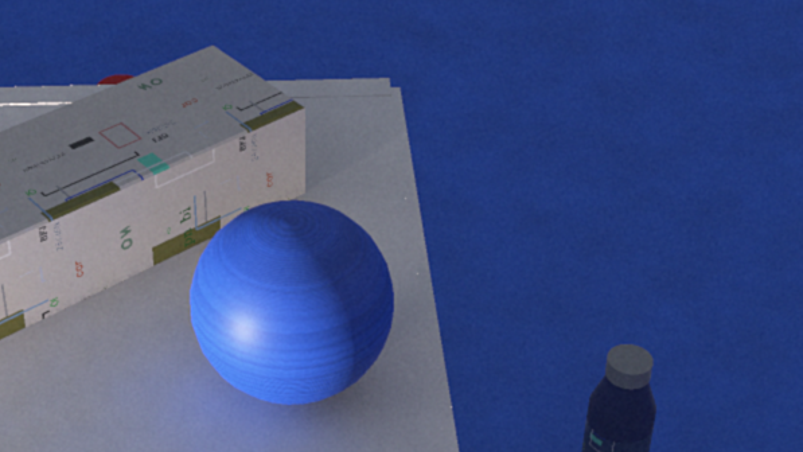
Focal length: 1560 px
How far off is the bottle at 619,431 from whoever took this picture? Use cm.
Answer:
104.4
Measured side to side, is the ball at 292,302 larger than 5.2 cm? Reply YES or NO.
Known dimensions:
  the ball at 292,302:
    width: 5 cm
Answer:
NO
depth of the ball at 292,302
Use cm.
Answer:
37.2
